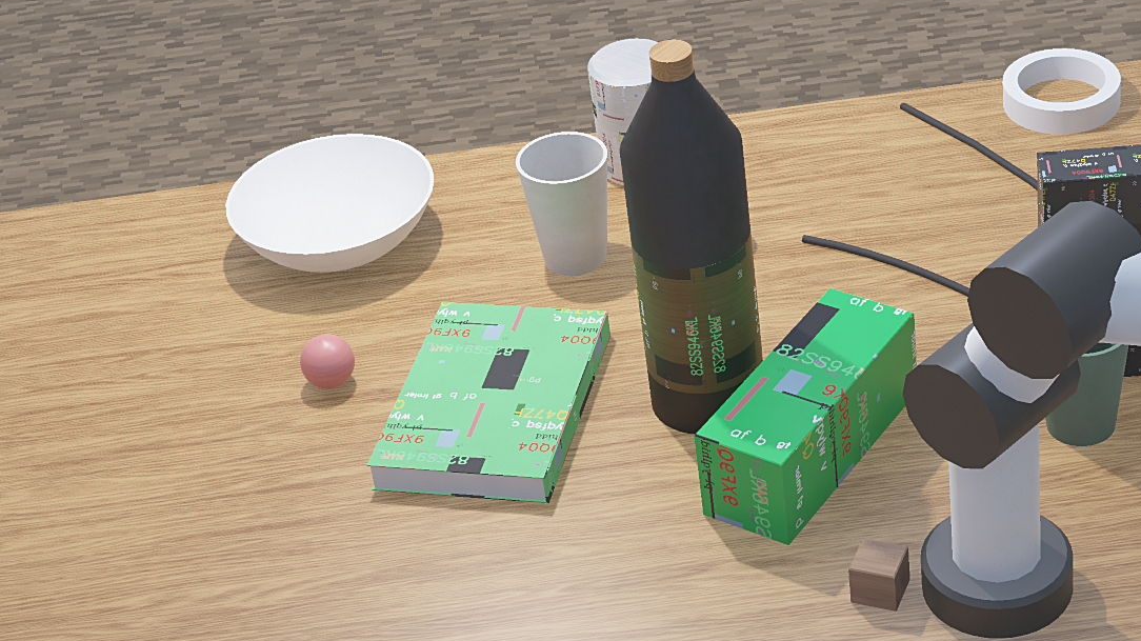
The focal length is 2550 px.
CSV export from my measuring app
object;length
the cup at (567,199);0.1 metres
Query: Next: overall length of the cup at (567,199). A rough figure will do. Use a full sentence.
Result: The true length of the cup at (567,199), not its pixel size, is 0.1 metres.
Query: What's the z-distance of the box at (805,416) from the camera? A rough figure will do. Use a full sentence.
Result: The box at (805,416) is at a depth of 1.6 metres.
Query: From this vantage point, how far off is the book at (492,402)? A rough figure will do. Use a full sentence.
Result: The scene depth at the book at (492,402) is 1.7 metres.
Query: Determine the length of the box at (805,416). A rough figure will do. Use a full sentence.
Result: The overall length of the box at (805,416) works out to 0.2 metres.
